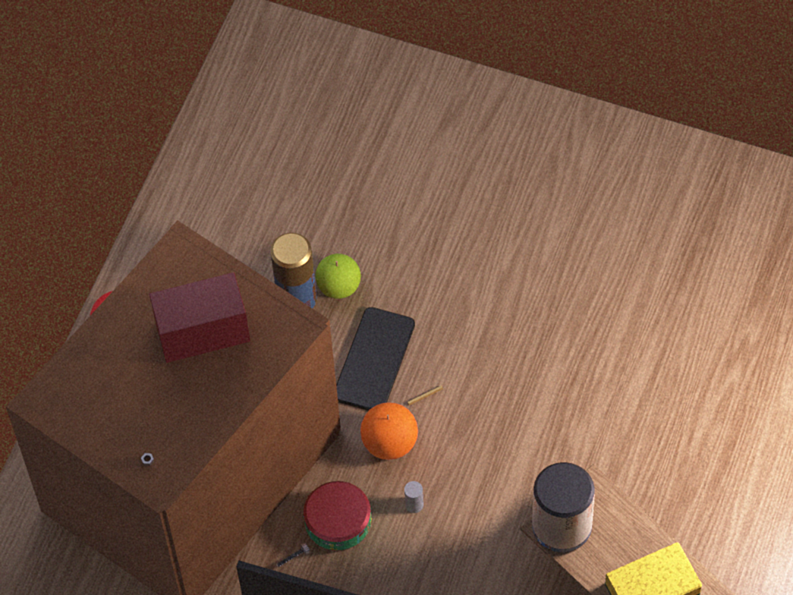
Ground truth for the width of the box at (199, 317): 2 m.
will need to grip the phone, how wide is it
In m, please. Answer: 0.07 m.
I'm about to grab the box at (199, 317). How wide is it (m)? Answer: That 2 m doesn't fit this picture. I'd estimate 0.1 m.
